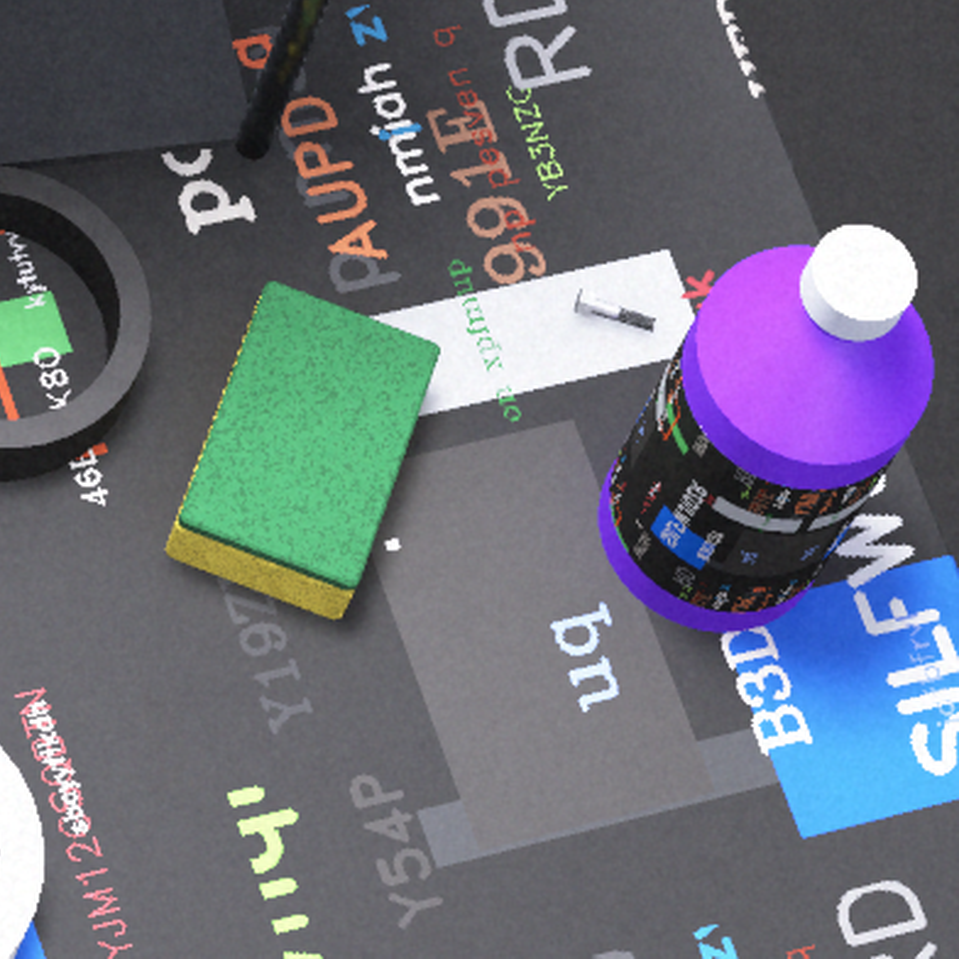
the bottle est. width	0.07 metres
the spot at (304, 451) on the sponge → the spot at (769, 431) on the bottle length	0.15 metres
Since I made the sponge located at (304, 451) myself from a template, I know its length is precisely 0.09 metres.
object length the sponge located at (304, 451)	0.09 metres
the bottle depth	1.85 metres
